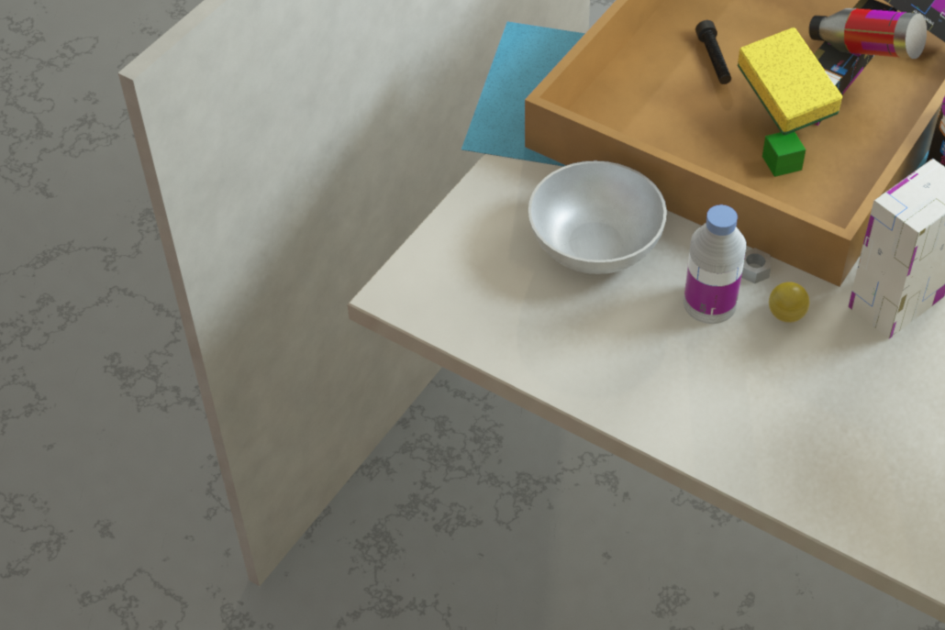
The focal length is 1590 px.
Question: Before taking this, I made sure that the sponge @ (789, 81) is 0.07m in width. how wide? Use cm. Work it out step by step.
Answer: True size ~ 7.0 cm, as given
So the width is 7.0 cm.
